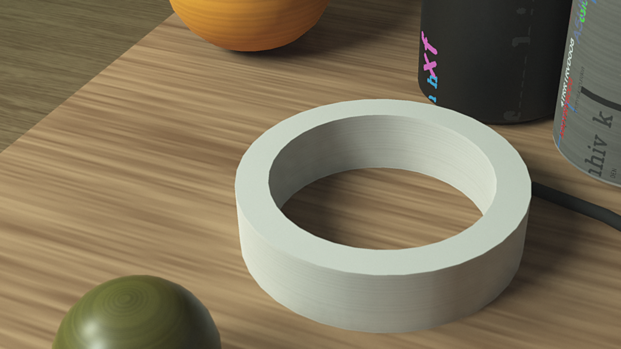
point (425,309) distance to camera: 27 cm
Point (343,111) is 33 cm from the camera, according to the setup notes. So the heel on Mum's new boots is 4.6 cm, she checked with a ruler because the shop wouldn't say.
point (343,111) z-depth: 33 cm
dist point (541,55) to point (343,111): 8 cm
